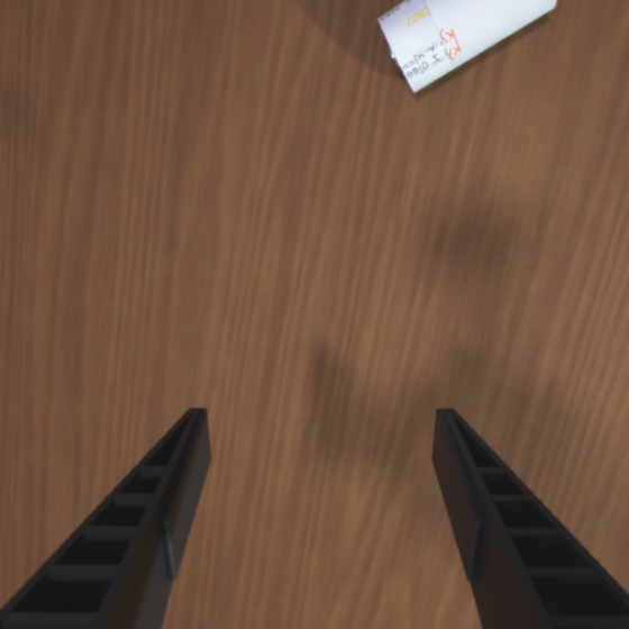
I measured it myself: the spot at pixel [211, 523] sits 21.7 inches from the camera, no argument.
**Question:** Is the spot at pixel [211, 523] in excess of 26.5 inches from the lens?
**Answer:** nope

